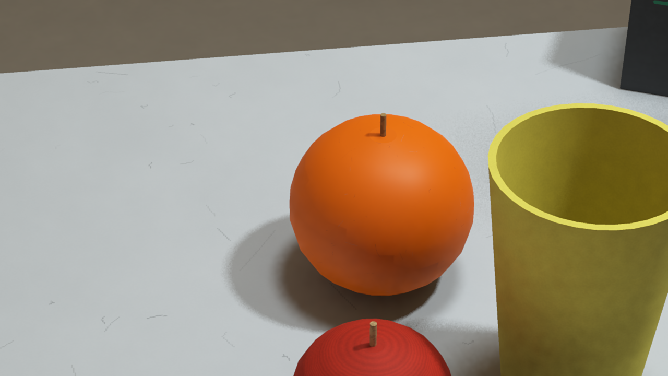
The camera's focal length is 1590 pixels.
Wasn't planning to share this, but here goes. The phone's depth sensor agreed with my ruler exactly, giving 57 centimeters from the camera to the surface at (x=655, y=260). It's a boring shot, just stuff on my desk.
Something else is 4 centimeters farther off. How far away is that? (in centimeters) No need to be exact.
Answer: That would be 61 centimeters.
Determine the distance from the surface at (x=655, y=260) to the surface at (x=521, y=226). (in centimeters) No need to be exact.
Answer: I get 5 centimeters.
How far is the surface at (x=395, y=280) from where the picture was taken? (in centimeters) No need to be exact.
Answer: 66 centimeters.
